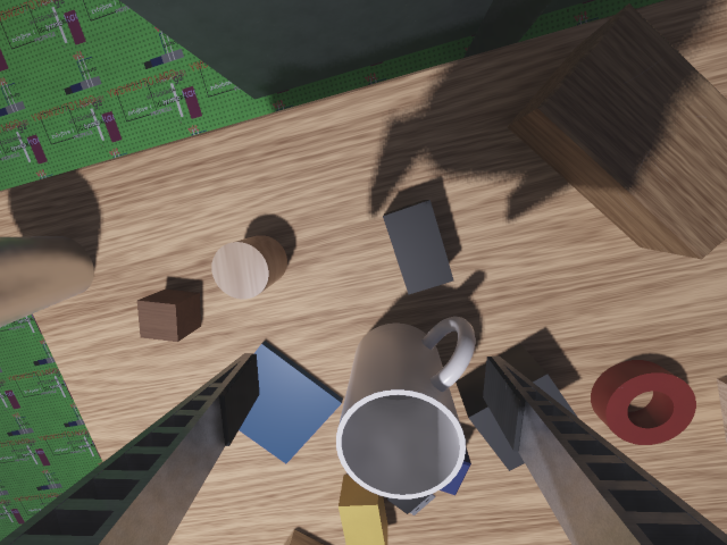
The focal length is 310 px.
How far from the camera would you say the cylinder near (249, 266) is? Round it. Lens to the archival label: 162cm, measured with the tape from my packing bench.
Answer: Close to 21cm.
